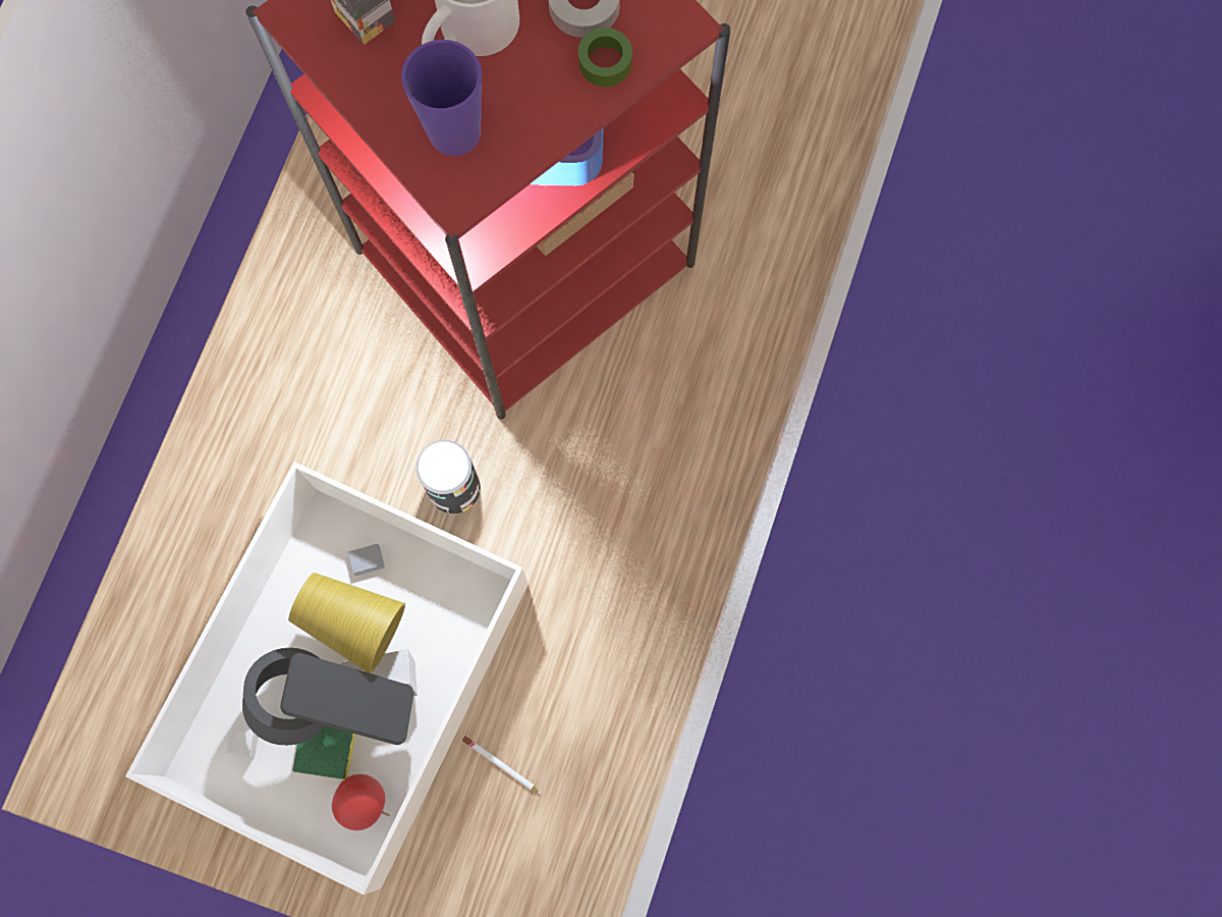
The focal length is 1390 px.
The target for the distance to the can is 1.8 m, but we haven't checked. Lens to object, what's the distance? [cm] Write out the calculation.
Actual size: about 6.3 cm
Edges: (424, 488), (473, 464)
Size in pixels = sqrt((473 - 424)^2 + (488 - 464)^2) = 55 px
Distance = focal length * actual size / size in pixels = 1390 * 6.3 / 55 = 159.2 cm
